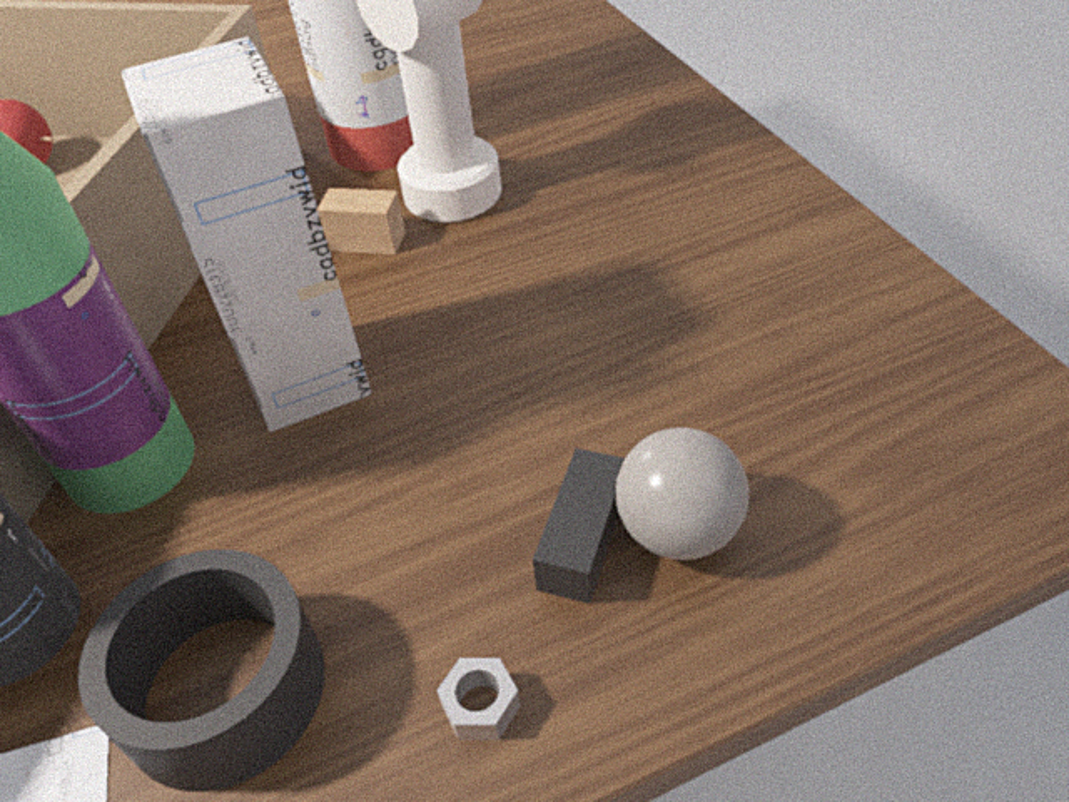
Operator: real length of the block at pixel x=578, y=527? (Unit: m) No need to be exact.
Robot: 0.08 m
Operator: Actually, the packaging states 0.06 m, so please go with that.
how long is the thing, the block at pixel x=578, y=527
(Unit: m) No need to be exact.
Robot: 0.06 m
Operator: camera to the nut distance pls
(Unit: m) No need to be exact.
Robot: 0.33 m
